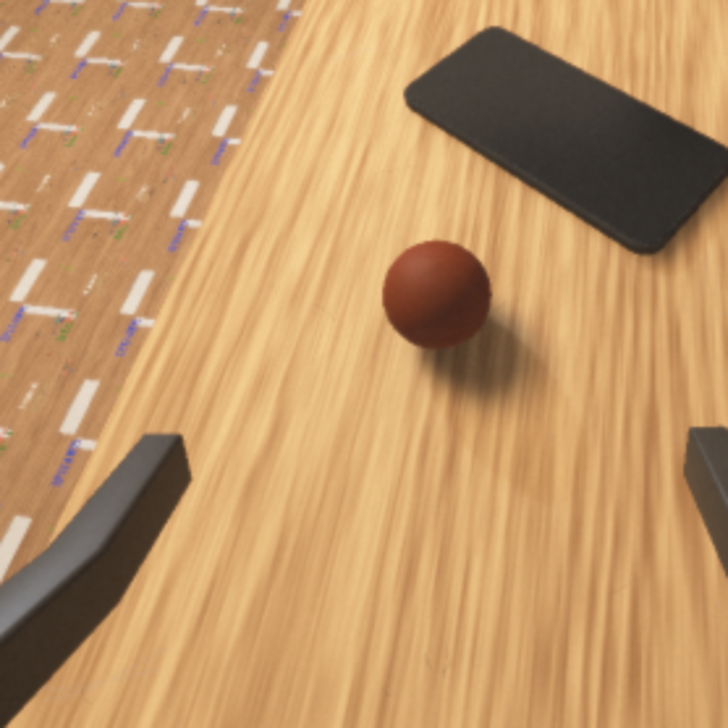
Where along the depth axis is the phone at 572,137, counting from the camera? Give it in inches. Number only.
11.7

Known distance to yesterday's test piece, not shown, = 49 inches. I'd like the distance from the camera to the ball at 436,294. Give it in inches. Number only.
9.4

